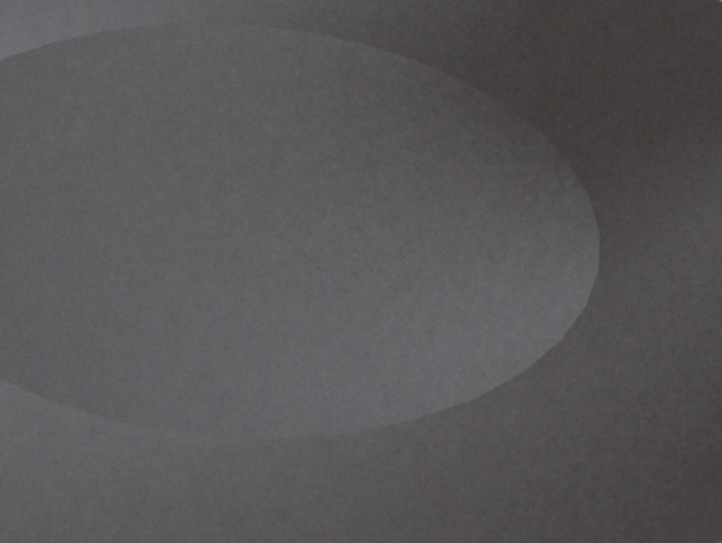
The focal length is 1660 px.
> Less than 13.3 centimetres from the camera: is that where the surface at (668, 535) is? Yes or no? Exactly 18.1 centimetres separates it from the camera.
no
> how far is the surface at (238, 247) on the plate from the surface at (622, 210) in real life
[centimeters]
5.8 centimetres
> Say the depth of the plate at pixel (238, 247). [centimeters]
23.6 centimetres
